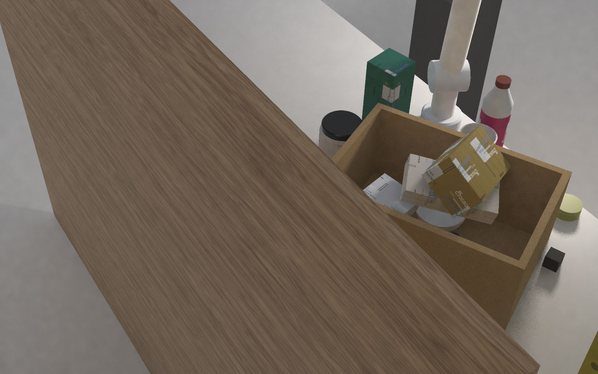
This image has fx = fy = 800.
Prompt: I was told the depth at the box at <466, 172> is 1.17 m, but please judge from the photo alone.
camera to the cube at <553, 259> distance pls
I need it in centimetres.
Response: 144.6 centimeters

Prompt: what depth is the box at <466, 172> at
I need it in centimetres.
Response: 133.4 centimeters

